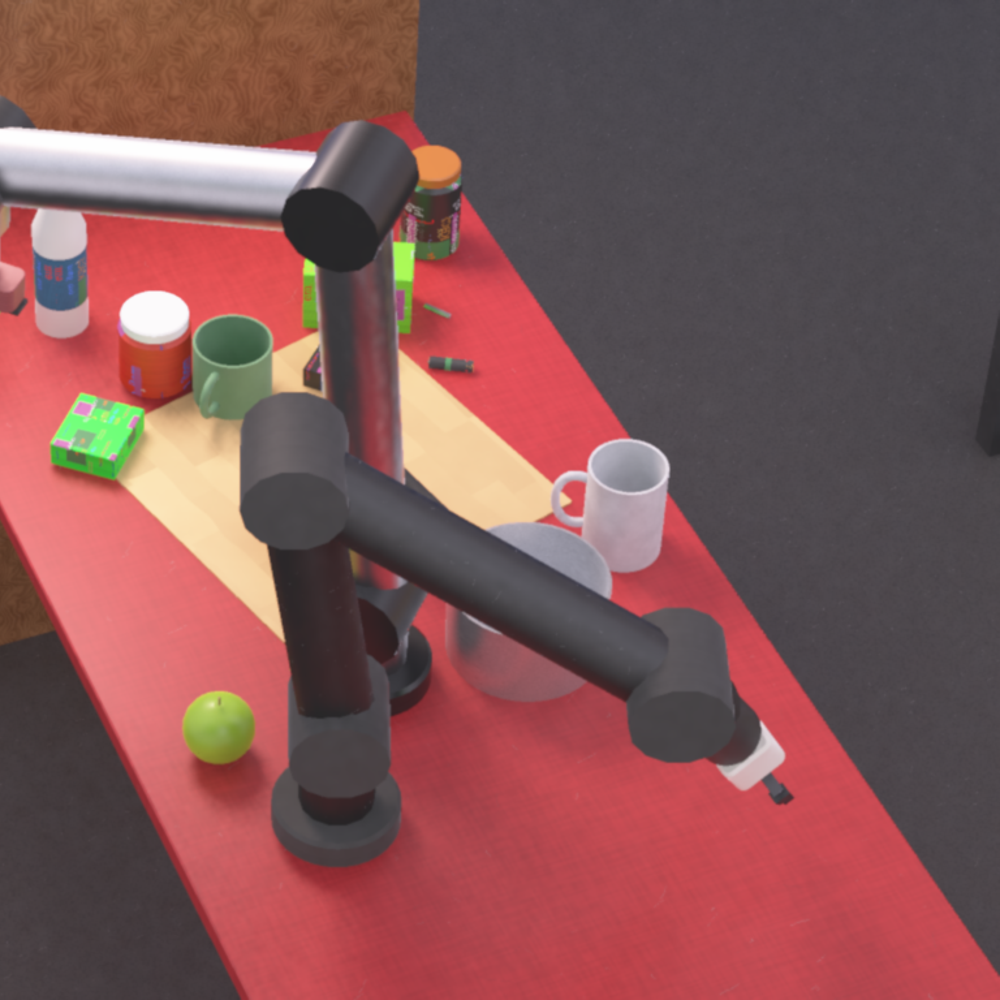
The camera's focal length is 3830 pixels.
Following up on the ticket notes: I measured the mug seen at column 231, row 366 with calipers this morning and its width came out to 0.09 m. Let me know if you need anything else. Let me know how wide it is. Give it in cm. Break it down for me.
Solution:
True span = 9.0 cm (your figure)
Answer: 9.0 cm
